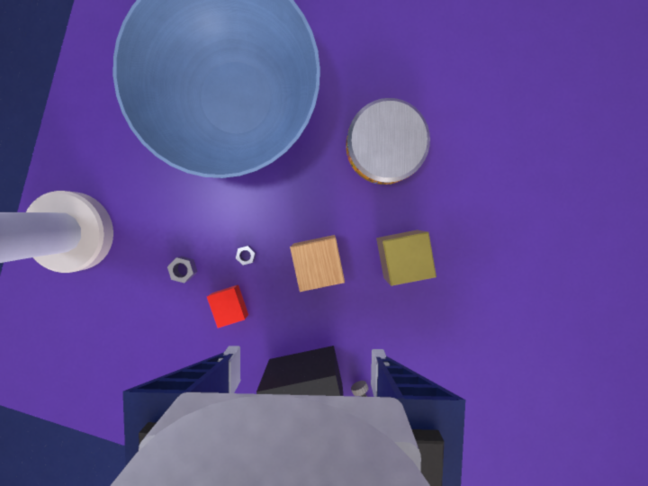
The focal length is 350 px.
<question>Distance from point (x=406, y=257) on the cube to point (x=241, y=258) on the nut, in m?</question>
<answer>Between point (x=241, y=258) on the nut and point (x=406, y=257) on the cube, the distance is 0.181 meters.</answer>
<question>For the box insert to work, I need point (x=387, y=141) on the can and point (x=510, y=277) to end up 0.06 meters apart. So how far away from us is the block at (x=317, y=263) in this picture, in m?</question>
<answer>The camera is separated from the block at (x=317, y=263) by 0.35 meters.</answer>
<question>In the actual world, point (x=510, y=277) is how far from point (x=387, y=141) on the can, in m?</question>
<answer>Between point (x=387, y=141) on the can and point (x=510, y=277), the distance is 0.212 meters.</answer>
